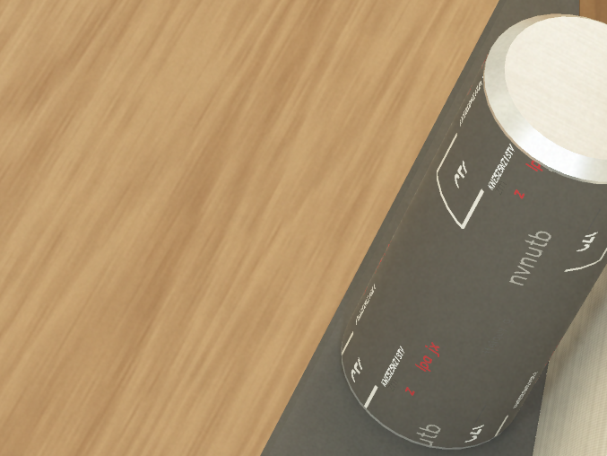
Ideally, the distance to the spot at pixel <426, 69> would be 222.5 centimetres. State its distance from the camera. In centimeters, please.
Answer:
228.3 centimetres
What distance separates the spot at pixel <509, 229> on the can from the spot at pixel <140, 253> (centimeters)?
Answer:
115.7 centimetres
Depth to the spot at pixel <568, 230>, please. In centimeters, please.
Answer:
99.5 centimetres
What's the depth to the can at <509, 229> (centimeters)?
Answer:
99.9 centimetres
